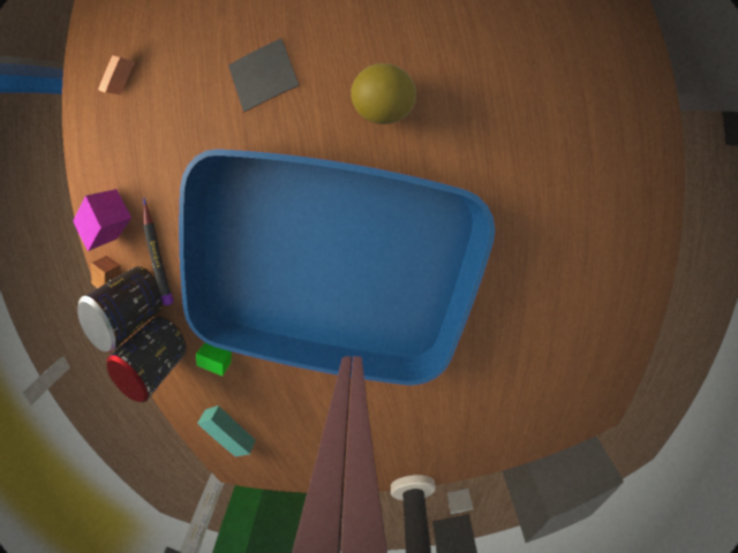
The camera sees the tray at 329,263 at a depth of 294 millimetres.
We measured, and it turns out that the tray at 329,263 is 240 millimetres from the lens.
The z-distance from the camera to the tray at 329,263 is 240 millimetres.
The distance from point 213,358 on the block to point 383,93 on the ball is 286 millimetres.
